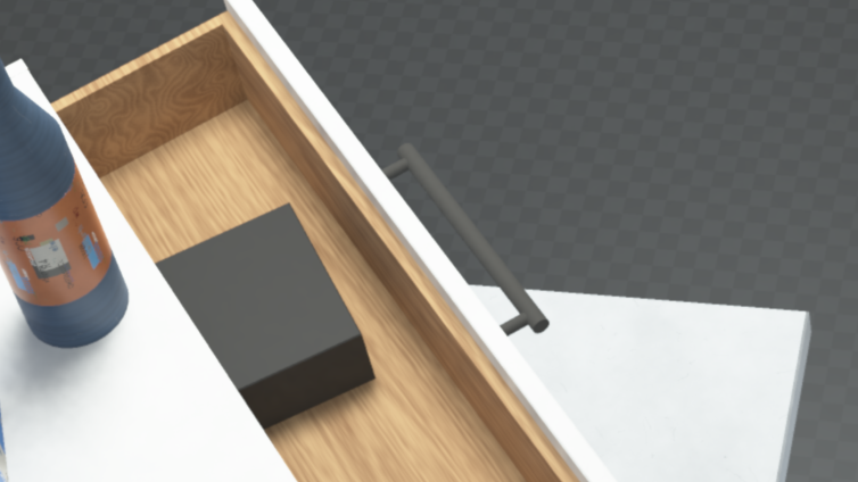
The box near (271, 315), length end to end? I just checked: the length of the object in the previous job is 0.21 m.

Approx. 0.12 m

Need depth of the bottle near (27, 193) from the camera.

Approx. 1.46 m

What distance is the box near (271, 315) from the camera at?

Approx. 1.62 m

